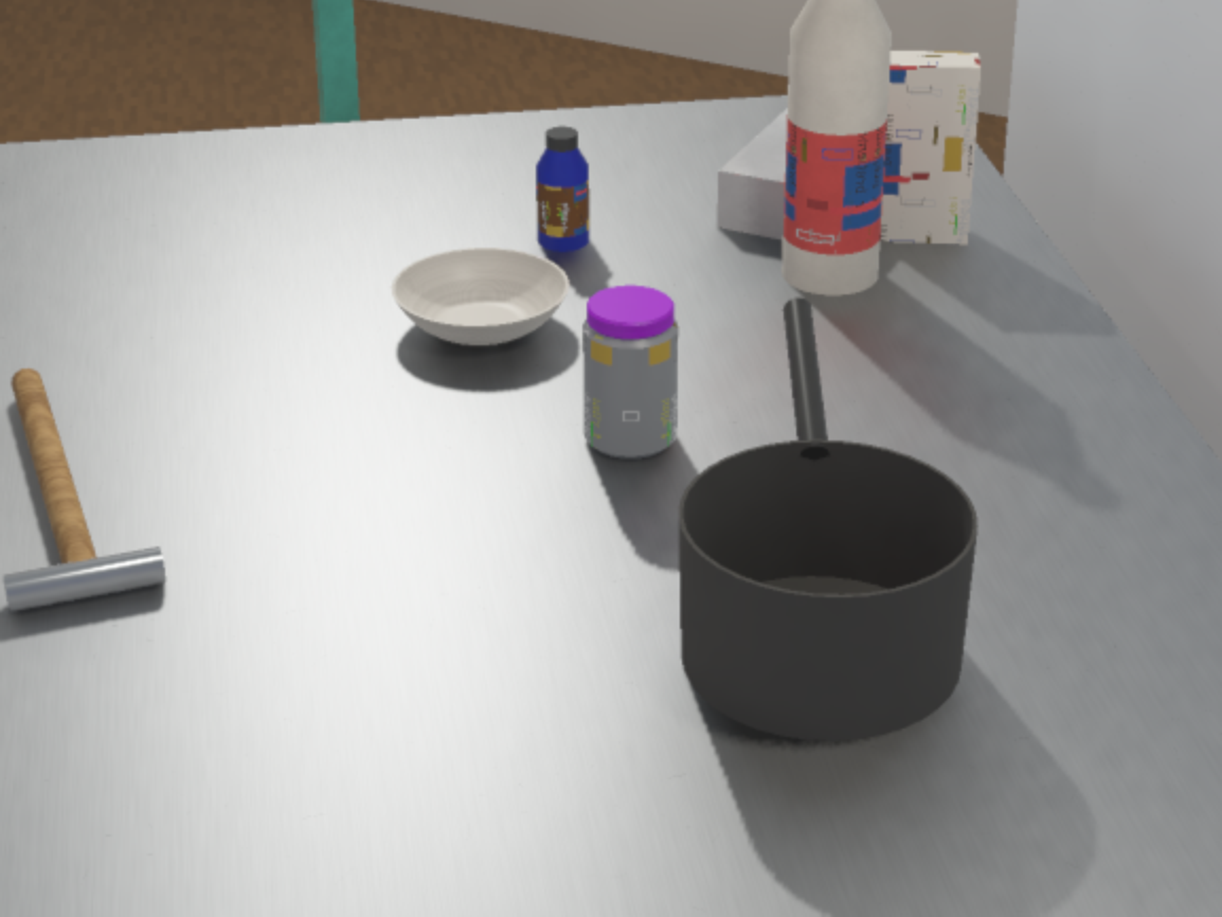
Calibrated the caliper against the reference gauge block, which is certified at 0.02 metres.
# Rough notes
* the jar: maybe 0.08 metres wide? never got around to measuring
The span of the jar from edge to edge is 0.07 metres.
